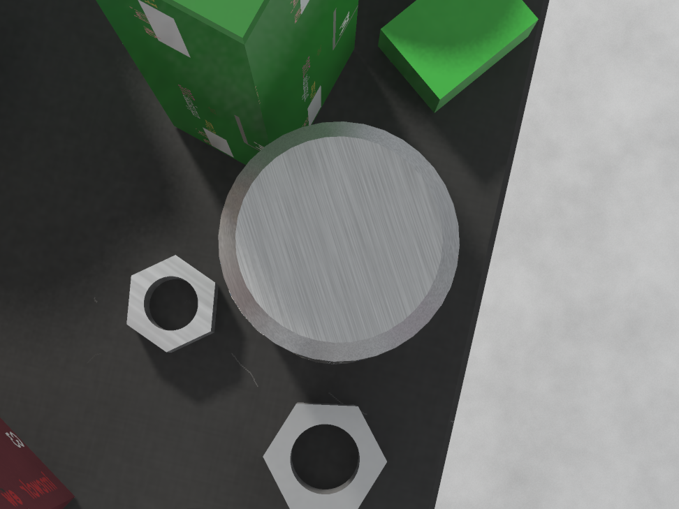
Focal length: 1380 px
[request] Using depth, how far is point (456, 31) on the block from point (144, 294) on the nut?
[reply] 124 millimeters.
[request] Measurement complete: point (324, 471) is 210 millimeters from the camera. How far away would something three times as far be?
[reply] 630 millimeters.
